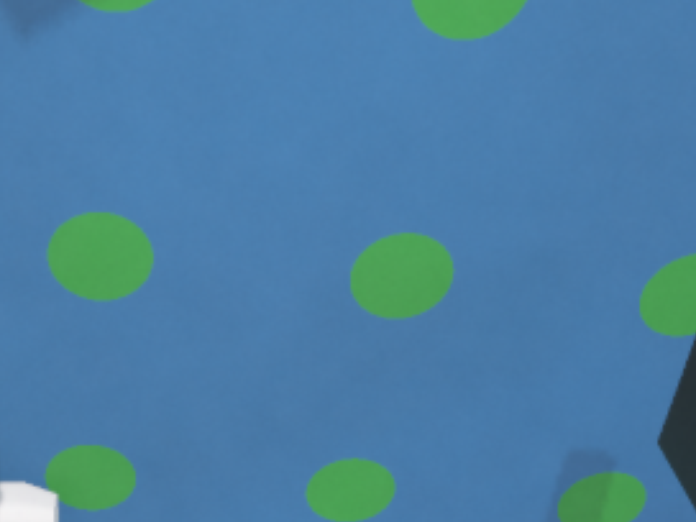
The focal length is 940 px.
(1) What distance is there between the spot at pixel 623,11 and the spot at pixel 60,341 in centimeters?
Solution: 10 centimetres
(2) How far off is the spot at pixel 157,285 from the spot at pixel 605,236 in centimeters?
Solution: 7.2 centimetres
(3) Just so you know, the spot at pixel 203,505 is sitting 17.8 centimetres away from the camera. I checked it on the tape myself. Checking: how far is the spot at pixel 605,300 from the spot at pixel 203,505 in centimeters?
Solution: 8.1 centimetres
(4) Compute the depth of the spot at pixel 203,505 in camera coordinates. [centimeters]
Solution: 17.8 centimetres
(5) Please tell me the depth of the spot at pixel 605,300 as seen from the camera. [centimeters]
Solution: 16.4 centimetres
